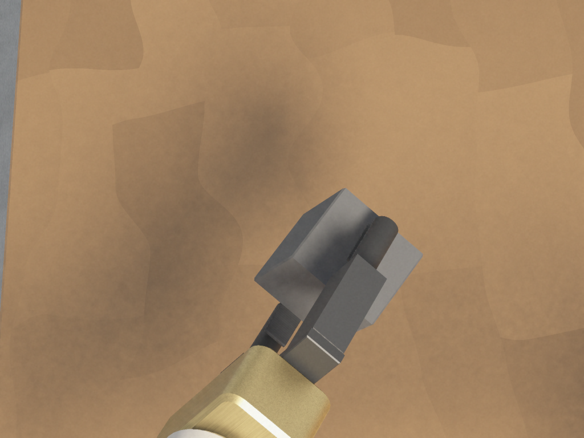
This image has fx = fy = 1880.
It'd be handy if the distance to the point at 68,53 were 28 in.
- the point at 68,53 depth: 49 in
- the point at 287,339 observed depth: 36 in
